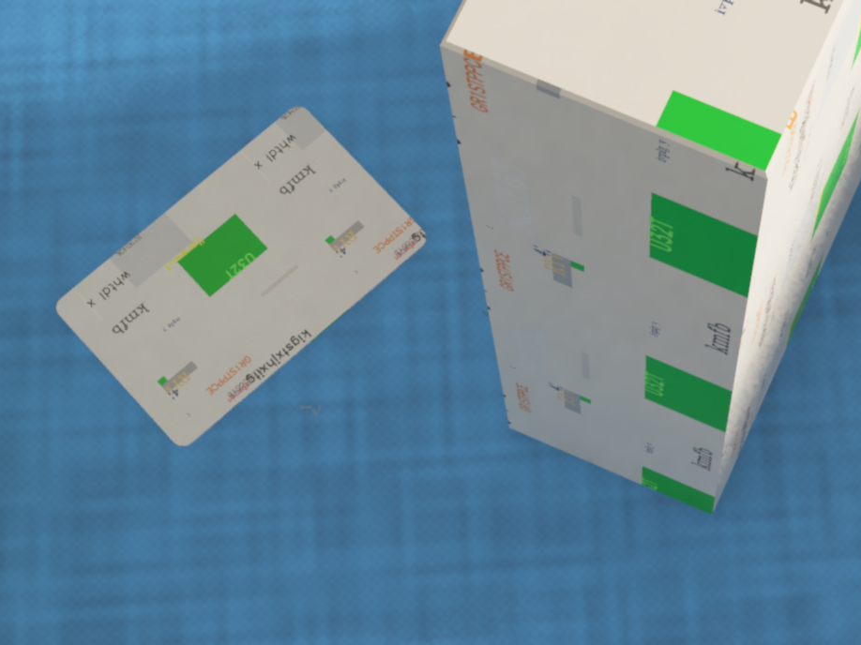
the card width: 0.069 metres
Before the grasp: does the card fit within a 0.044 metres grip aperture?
Nope
